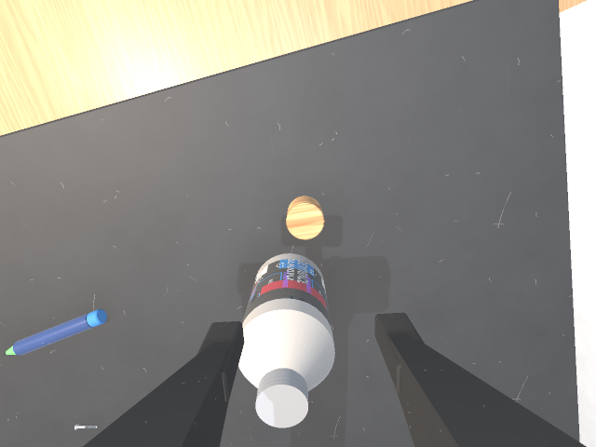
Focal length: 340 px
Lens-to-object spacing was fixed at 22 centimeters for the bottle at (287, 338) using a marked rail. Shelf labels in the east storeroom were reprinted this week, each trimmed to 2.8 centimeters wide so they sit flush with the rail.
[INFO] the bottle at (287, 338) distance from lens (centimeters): 22
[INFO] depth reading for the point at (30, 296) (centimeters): 35.2
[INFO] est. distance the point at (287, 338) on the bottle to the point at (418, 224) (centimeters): 18.2
